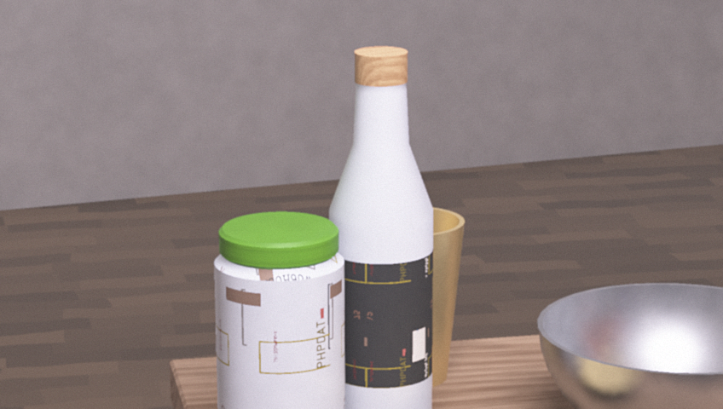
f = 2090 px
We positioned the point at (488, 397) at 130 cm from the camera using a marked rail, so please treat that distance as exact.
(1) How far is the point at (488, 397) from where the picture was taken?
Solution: It's 130 cm.
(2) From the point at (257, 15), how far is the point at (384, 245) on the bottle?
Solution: It comes to 313 cm.
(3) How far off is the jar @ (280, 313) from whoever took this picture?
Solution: Depth: 114.3 cm.
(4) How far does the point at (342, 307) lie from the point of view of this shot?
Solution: 117.1 cm.
